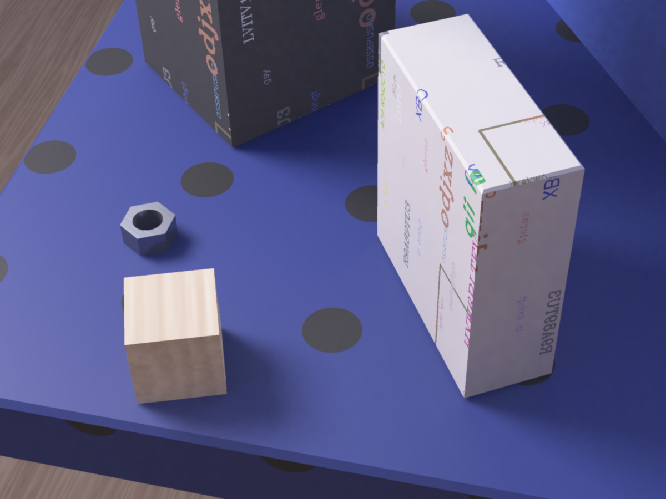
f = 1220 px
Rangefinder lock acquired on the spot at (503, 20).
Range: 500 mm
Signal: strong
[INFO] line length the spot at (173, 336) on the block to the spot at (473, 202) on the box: 95 mm
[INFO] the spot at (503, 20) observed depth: 500 mm
